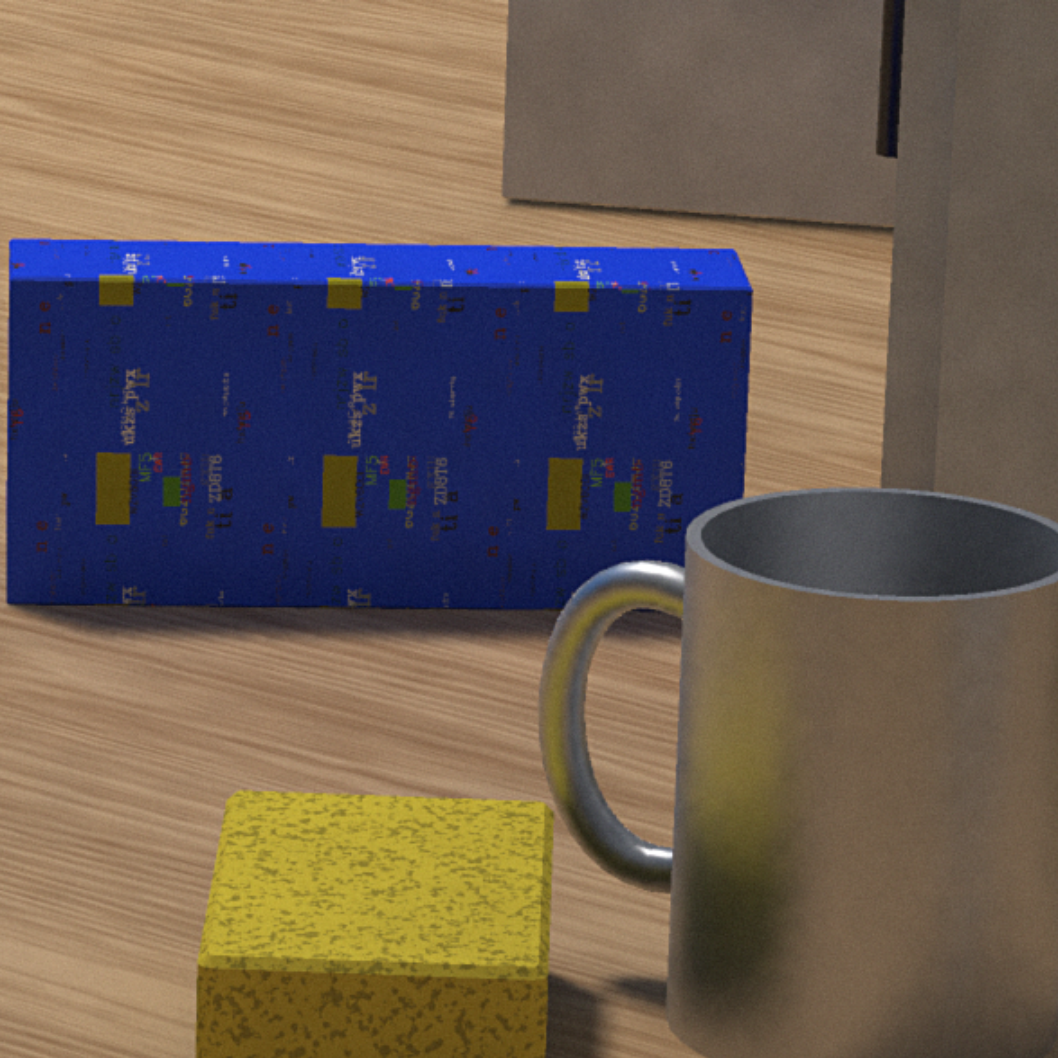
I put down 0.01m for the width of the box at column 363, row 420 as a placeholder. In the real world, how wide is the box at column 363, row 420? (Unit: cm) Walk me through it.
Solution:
Depth ≈ 166.2 cm
Edges: (376, 608), (381, 244)
Apparent size = sqrt((381 - 376)^2 + (608 - 244)^2) = 364 px
Focal length ≈ 6730 px
True size = depth * apparent size / focal length = 166.2 * 364 / 6730 = 9.0 cm
